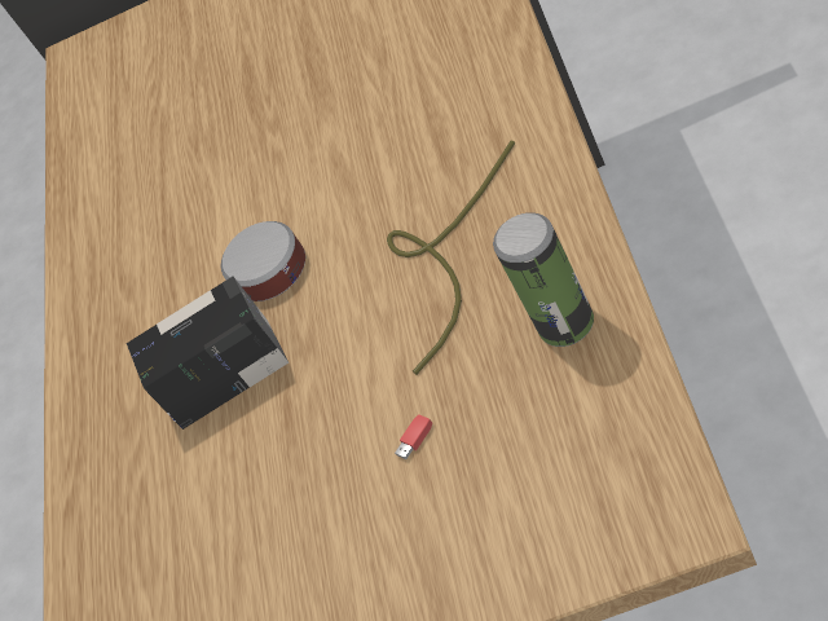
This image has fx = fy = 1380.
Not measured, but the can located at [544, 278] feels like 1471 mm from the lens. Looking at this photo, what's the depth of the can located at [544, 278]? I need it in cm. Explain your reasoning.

True size ~ 5.2 cm
Edge pixels: (517, 293), (571, 266)
Size in pixels = sqrt((571 - 517)**2 + (293 - 266)**2) = 60 px
Depth = focal length * true size / size in pixels = 1380 * 5.2 / 60 = 119.6 cm
